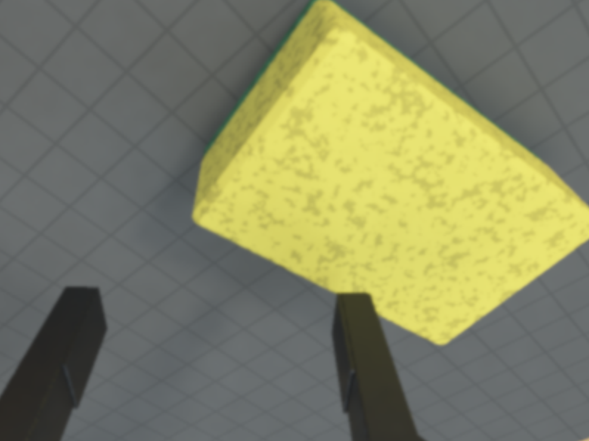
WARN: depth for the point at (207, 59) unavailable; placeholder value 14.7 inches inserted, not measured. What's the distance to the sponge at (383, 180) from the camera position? 4.6 inches
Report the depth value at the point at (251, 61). 5.2 inches
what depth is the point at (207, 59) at 5.2 inches
